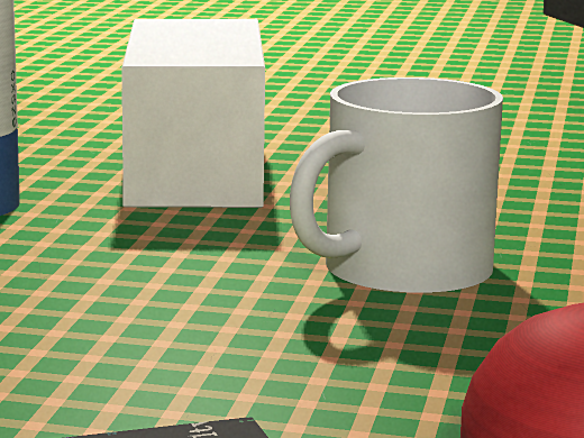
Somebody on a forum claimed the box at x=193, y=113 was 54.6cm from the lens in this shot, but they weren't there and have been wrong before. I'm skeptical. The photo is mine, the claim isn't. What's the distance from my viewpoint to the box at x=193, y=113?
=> 81.9cm
